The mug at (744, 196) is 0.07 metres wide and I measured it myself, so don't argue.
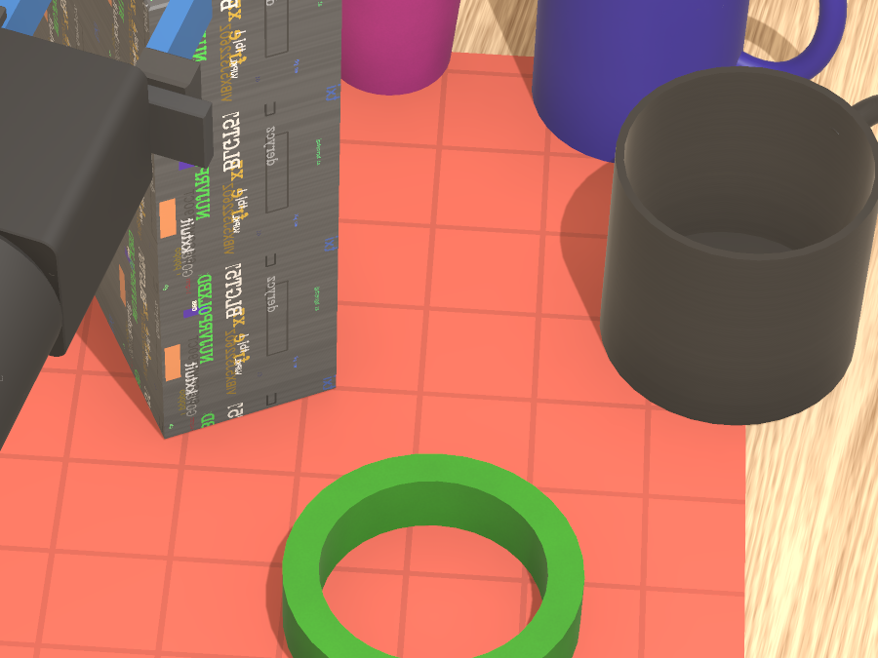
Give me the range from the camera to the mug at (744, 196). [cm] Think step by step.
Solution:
True size ≈ 7.0 cm, as given
Opposite edges: (610, 217), (866, 273)
Apparent size = √((866 − 610)² + (273 − 217)²) = 262 px
Focal length ≈ 3910 px
Depth = focal length × true size ÷ apparent size = 3910 × 7.0 ÷ 262 = 104.5 cm
